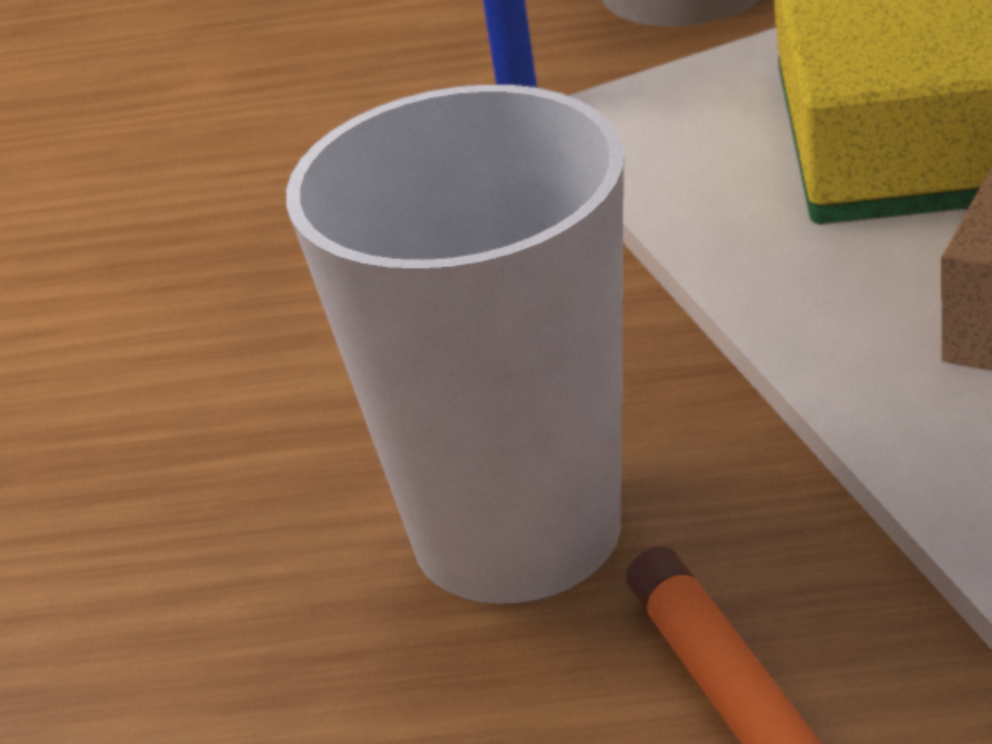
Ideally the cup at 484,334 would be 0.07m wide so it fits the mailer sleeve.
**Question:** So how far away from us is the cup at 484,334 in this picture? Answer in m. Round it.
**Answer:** around 0.43m

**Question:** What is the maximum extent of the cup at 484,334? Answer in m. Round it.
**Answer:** around 0.12m

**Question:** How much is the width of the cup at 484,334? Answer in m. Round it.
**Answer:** around 0.06m

